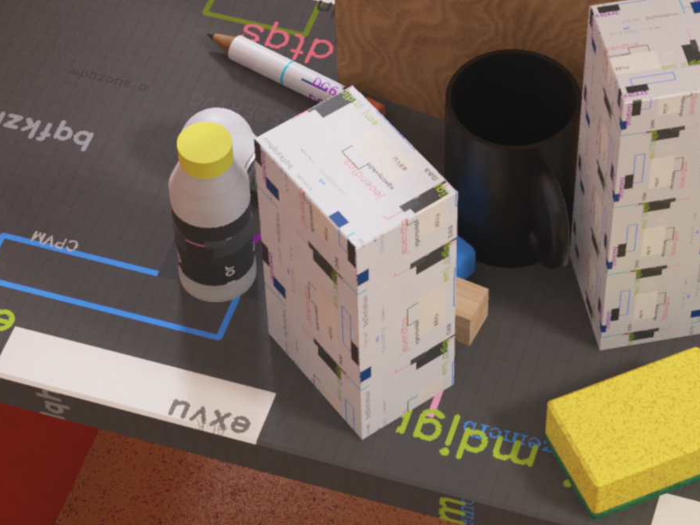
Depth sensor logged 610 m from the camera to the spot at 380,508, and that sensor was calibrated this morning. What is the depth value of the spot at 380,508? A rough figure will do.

About 2.2 m, going by the photo. Is 610 m a typo?

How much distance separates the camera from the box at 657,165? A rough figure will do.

1.3 m

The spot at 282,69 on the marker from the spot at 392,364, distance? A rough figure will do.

0.3 m

